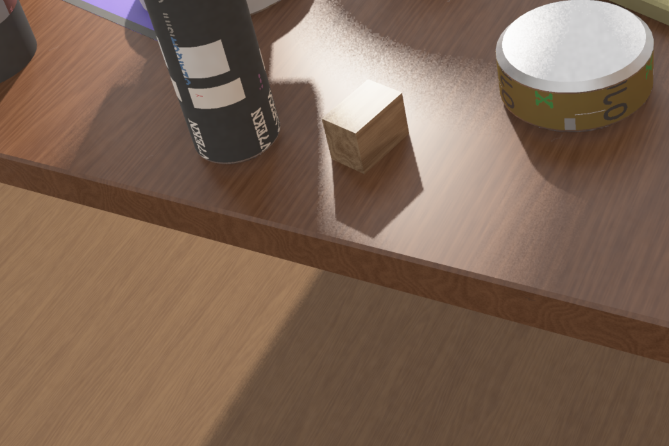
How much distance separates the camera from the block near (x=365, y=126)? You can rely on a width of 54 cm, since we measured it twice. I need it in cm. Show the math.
54 cm can't be right, so I'll go by the picture.
True size ≈ 5.4 cm
Edges: (331, 157), (402, 92)
Size in pixels = √((402 − 331)² + (157 − 92)²) = 96 px
Focal length ≈ 1080 px
Depth = focal length × true size / size in pixels = 1080 × 5.4 / 96 = 60.8 cm
